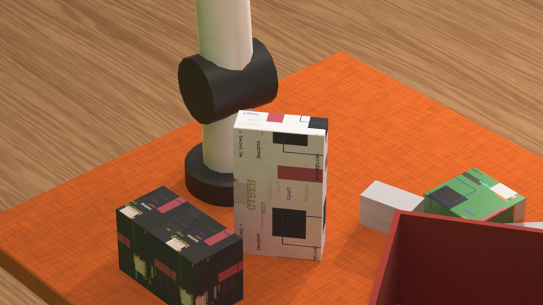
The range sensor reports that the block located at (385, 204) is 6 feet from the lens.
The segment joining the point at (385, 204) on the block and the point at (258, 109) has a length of 1 foot.
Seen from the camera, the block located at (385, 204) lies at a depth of 6 feet.
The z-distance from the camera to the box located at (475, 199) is 6.1 feet.
